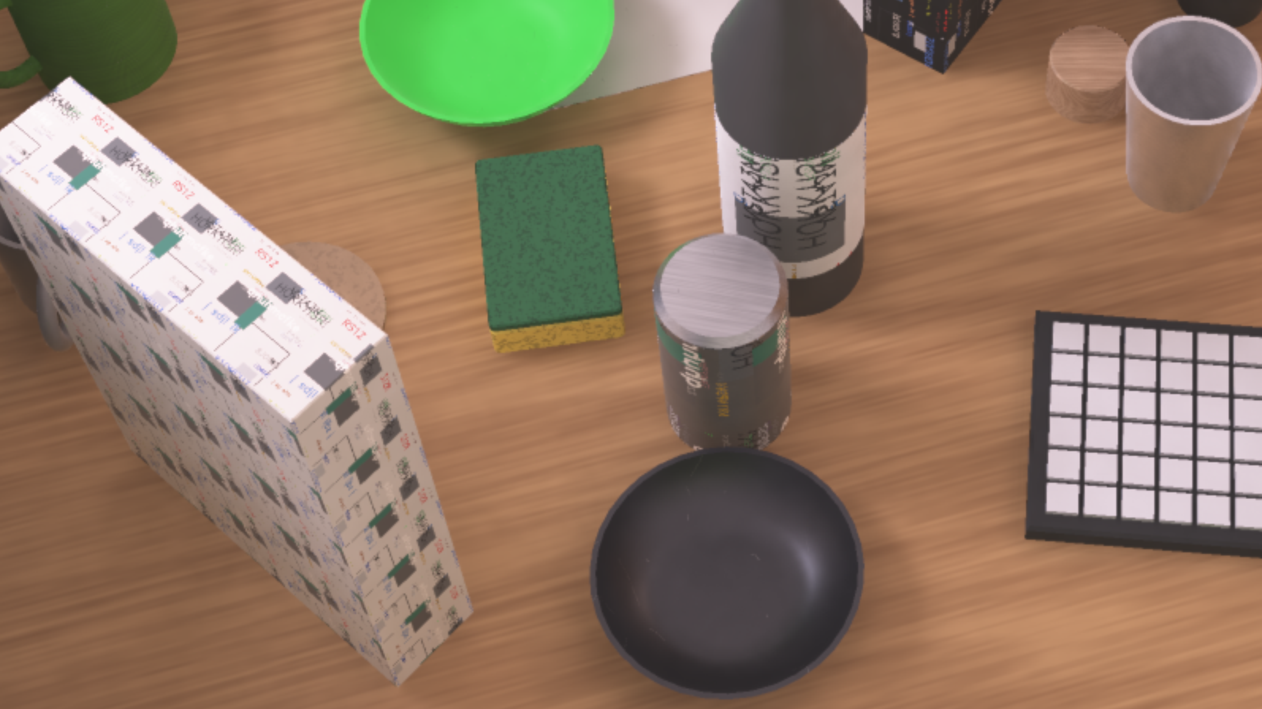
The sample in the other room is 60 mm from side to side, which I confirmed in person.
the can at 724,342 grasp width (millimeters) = 64
